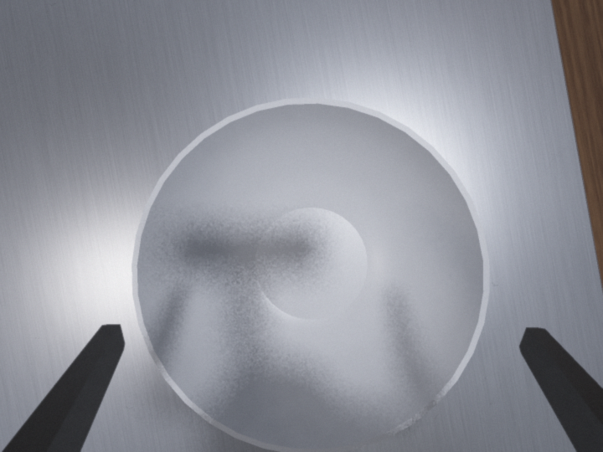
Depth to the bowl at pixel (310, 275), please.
Maybe 28.4cm.
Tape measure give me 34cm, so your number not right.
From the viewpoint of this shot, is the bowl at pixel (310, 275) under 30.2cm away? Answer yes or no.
no
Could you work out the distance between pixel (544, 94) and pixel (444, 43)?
8.7cm
